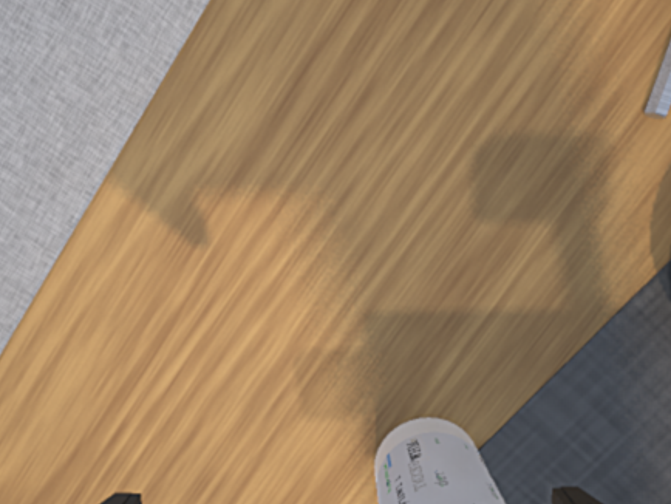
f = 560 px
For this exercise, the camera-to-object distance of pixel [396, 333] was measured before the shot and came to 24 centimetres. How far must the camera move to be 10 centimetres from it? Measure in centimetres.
That would be 14 centimetres.
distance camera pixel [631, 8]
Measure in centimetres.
The depth is 22 centimetres.
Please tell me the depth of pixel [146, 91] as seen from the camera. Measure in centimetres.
The camera is 90 centimetres from pixel [146, 91].
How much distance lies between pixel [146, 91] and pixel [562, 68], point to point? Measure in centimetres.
I get 79 centimetres.
